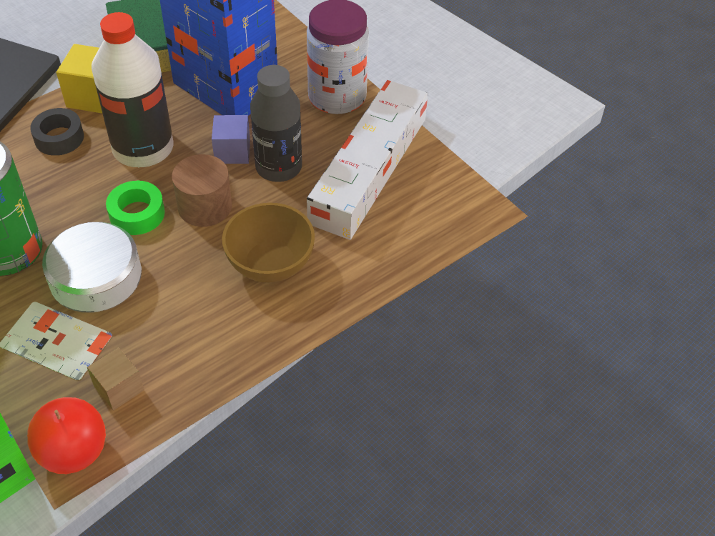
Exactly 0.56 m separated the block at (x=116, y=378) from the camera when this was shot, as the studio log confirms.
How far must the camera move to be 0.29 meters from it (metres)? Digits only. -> 0.27
